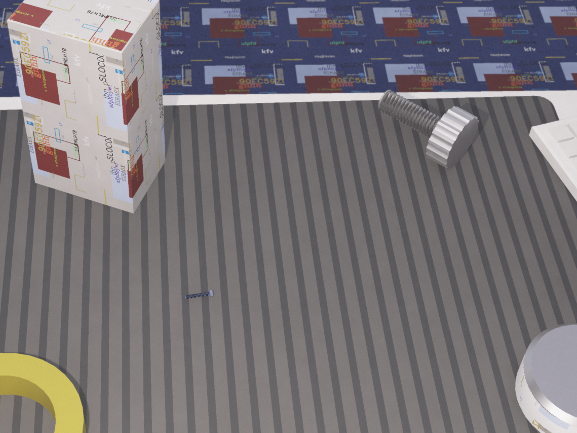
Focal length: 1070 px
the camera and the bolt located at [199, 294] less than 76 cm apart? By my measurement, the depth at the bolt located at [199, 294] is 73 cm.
yes
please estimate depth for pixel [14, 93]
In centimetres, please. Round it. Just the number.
186
